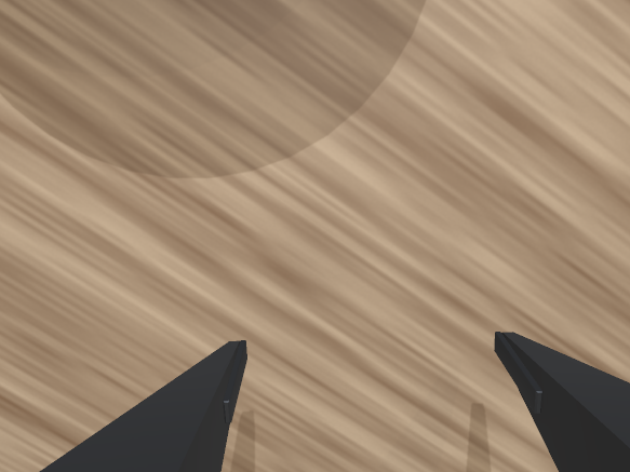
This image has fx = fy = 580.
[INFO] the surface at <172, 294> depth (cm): 15.1
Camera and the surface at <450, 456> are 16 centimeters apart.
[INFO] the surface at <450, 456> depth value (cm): 16
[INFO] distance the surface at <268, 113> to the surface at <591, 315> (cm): 9.6
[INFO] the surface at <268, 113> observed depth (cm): 13.6
